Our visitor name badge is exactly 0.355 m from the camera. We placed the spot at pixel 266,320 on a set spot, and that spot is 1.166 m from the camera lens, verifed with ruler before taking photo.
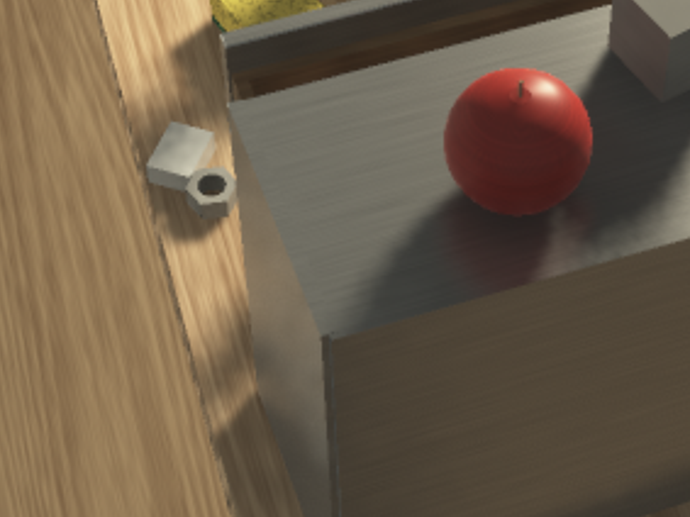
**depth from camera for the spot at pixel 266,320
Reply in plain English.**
The stated value is 1.166 m.

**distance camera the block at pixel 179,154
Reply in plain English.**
The camera is 1.396 m from the block at pixel 179,154.

